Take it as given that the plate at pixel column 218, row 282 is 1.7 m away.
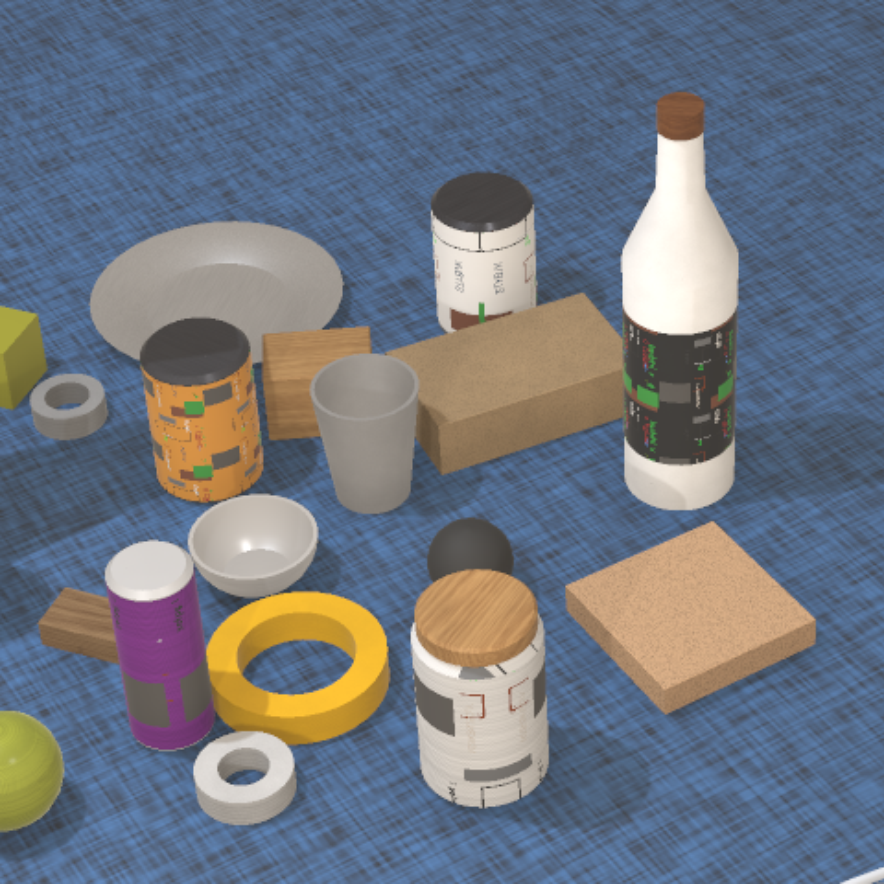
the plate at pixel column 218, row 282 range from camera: 1.7 m.
